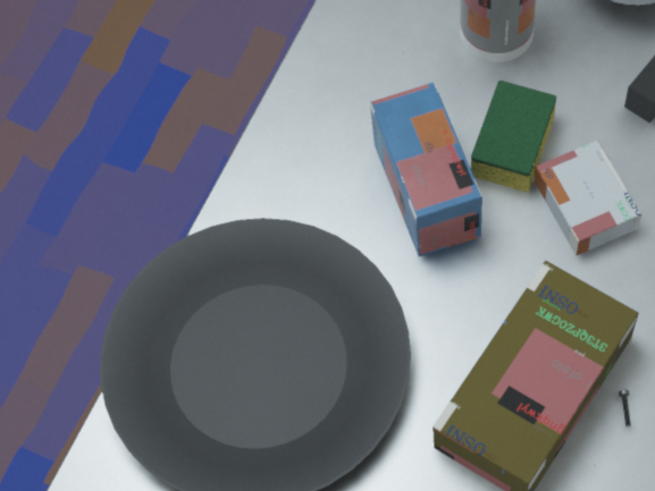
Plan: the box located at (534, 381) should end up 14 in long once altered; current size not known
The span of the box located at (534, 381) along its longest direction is 7 in.
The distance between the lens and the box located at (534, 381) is 47 in.
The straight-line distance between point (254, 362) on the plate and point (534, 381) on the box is 10 in.
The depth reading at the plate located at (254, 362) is 49 in.
